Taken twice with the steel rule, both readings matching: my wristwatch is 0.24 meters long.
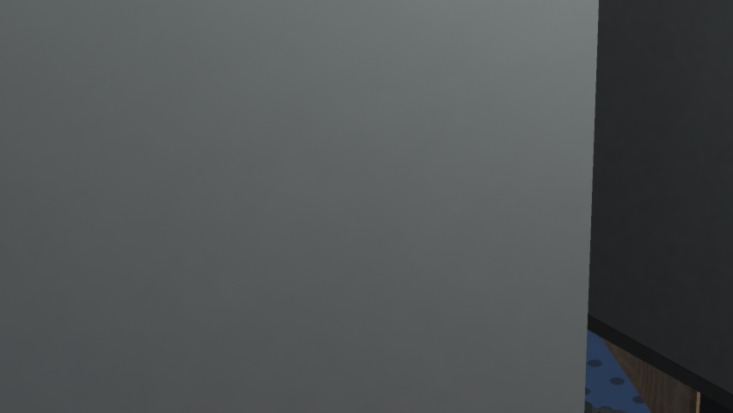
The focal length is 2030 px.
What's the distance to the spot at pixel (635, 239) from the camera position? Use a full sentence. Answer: The camera is separated from the spot at pixel (635, 239) by 1.191 meters.
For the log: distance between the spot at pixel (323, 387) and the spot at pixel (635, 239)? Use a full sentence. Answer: A straight line from the spot at pixel (323, 387) to the spot at pixel (635, 239) would be 0.377 meters long.
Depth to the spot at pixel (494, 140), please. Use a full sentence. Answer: The range from the camera to the spot at pixel (494, 140) is 0.809 meters.
